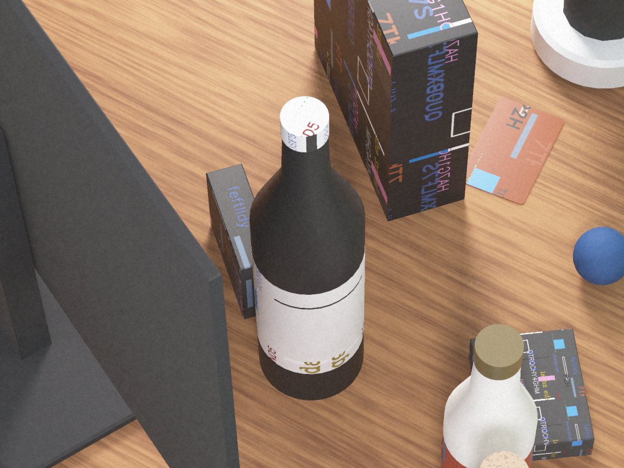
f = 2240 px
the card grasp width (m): 0.05
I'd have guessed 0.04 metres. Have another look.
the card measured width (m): 0.05
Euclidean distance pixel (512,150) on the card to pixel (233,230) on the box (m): 0.25
